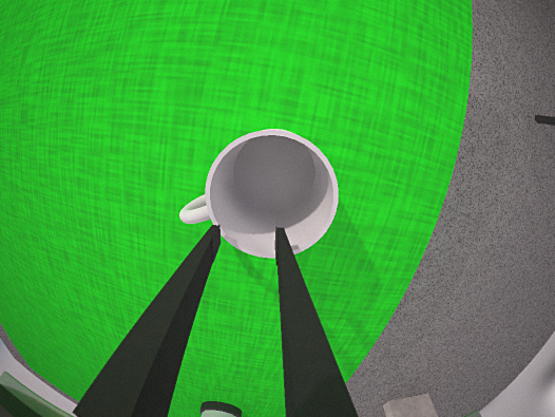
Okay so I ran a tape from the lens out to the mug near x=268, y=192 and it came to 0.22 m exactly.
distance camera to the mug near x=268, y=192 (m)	0.22
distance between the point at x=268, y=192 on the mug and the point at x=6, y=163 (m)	0.44
